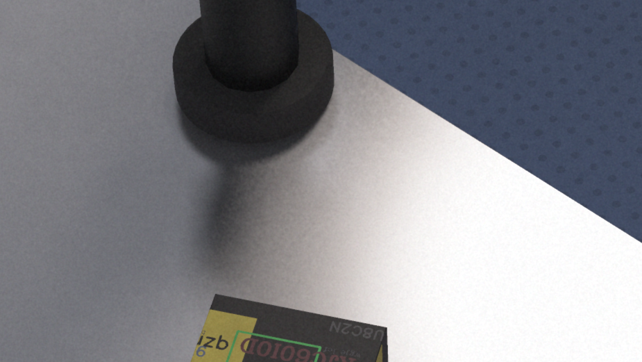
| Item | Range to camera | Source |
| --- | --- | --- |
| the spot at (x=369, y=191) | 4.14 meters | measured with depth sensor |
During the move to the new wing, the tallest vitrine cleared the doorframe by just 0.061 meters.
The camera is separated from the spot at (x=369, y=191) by 4.14 meters.
